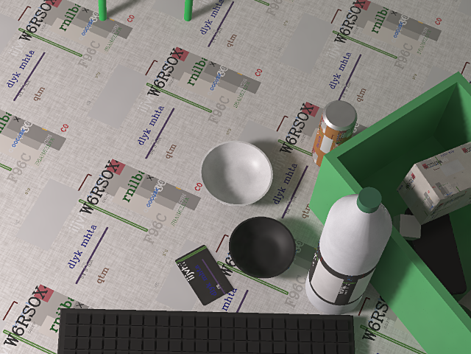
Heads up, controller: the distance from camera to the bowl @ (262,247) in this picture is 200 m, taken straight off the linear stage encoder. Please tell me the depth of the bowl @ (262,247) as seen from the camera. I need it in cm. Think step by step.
200 m can't be right, so I'll go by the picture.
Actual size ≈ 10.1 cm
Edges: (229, 247), (295, 247)
Size in the image = 295 − 229 = 66 px
Focal length ≈ 1180 px
Depth = focal length × actual size ÷ size in the image = 1180 × 10.1 ÷ 66 = 180.6 cm
